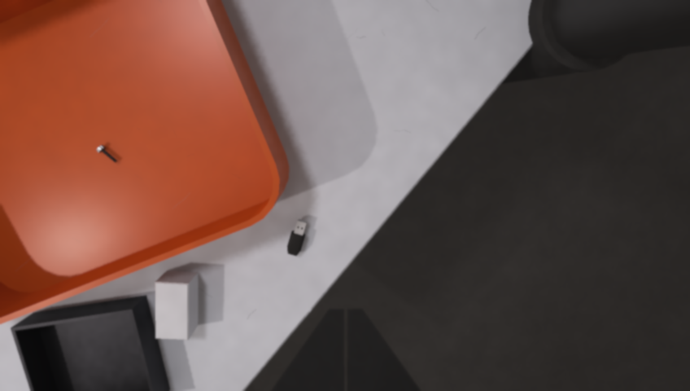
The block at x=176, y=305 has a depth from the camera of 39.3cm.
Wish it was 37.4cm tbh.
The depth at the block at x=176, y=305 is 39.3cm.
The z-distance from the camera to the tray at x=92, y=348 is 42.7cm.
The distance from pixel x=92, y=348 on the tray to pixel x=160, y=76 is 25.8cm.
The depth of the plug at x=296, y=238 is 40.2cm.
